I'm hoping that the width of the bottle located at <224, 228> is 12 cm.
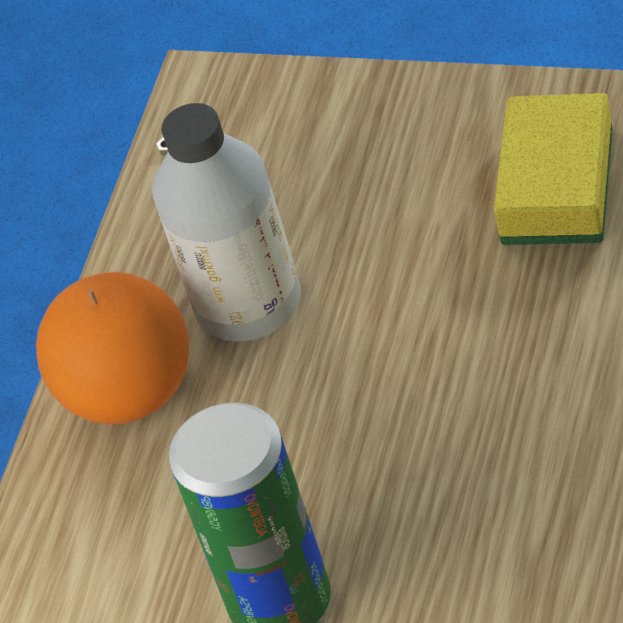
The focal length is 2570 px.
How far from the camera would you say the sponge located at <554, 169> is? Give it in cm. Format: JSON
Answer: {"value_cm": 138.7}
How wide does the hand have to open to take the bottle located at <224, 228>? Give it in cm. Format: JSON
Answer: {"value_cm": 6}
